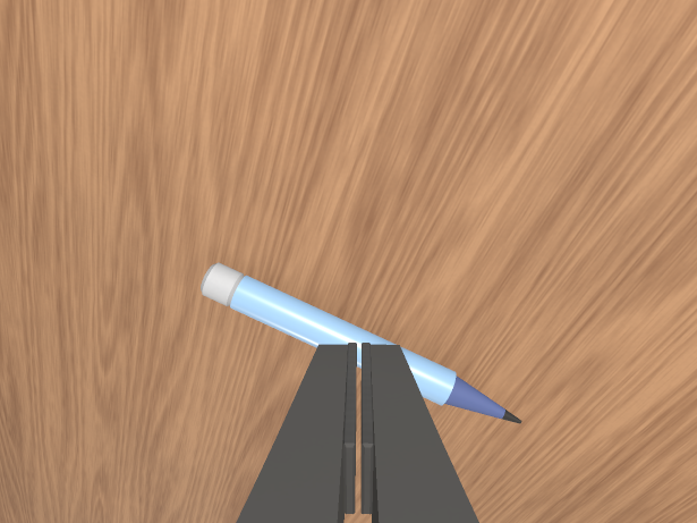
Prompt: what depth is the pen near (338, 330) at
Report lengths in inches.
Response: 5.2 inches

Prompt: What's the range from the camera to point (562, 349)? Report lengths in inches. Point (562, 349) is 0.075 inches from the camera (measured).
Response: Roughly 4.9 inches. The 0.075 inches figure must have the wrong number or unit.

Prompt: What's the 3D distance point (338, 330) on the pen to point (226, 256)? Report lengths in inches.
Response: 1.3 inches

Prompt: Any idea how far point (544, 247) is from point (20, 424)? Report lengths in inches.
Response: 8.3 inches

